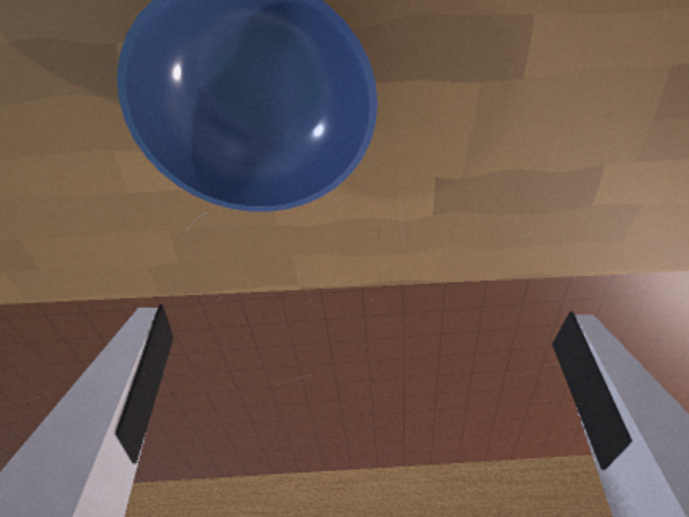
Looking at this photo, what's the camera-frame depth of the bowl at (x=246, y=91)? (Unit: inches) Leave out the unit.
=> 8.1
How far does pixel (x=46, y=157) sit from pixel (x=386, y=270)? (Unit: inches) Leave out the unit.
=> 7.3
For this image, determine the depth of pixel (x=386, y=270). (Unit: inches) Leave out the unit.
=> 11.4
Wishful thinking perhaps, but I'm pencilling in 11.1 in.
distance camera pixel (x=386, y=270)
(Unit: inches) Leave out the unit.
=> 11.4
